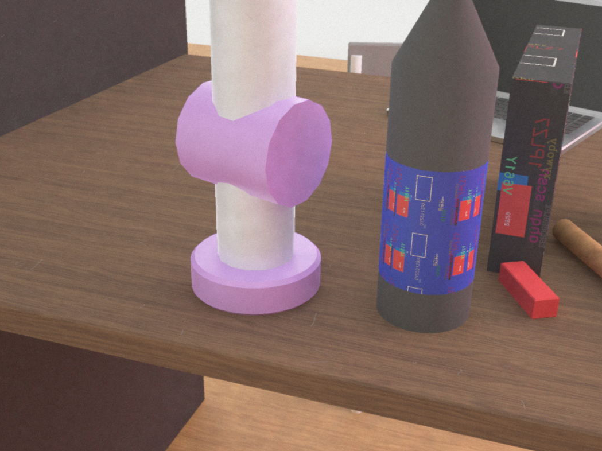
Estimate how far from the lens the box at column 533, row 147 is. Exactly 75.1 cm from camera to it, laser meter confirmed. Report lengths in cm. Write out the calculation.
Distance from the camera = 75.1 cm (as stated)
So the depth is 75.1 cm.
